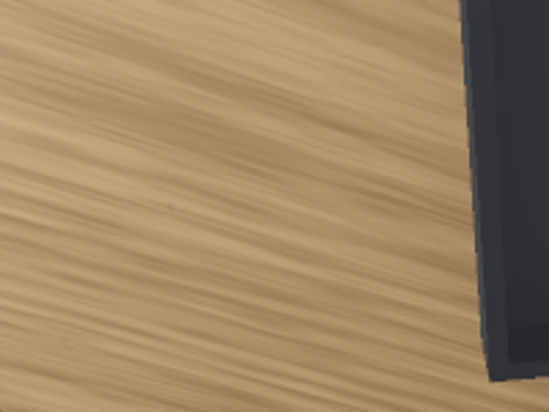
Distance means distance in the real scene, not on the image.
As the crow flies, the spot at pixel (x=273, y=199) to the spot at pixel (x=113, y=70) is 6.1 cm.
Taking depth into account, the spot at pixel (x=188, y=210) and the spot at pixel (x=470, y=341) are 10.4 cm apart.
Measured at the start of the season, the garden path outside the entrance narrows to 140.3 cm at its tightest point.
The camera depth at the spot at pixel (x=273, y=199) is 28 cm.
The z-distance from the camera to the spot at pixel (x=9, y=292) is 30.4 cm.
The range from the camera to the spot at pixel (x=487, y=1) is 22.4 cm.
